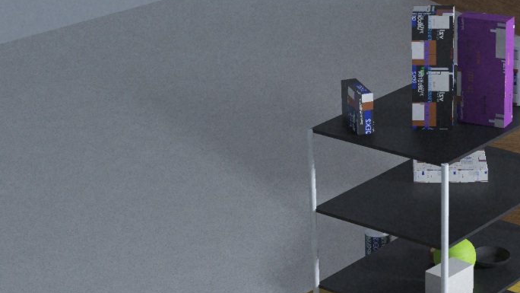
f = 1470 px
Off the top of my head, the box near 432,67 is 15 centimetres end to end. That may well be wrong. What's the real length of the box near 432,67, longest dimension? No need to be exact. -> Approximately 21 centimetres.
